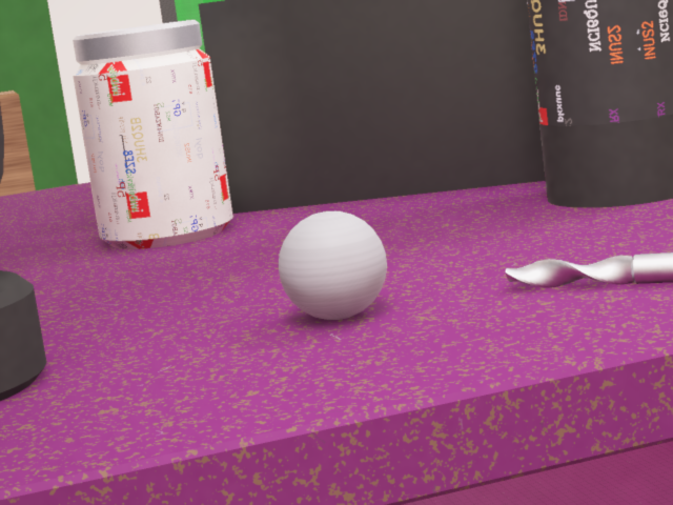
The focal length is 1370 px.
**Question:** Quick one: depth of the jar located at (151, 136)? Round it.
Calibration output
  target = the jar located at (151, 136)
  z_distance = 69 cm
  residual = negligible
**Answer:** 69 cm.

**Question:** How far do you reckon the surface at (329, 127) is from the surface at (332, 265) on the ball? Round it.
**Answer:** 29 cm.

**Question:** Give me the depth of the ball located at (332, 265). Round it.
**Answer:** 48 cm.

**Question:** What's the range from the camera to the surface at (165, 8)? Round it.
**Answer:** 581 cm.

